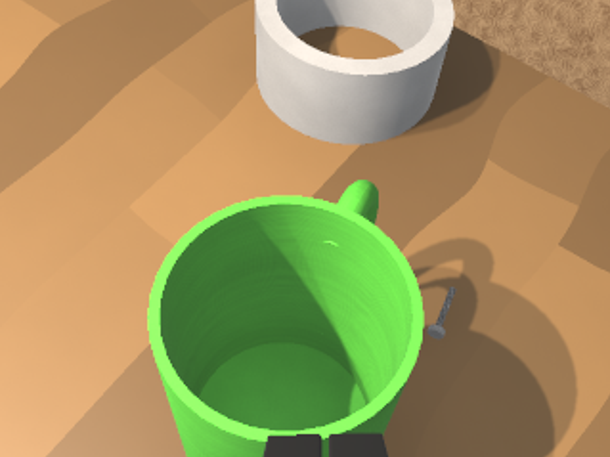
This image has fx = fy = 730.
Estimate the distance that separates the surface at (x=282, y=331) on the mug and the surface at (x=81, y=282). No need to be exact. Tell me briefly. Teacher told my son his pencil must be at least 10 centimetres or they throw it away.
About 9 centimetres, straight-line.
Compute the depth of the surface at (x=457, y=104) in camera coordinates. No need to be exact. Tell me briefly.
38 centimetres or so.
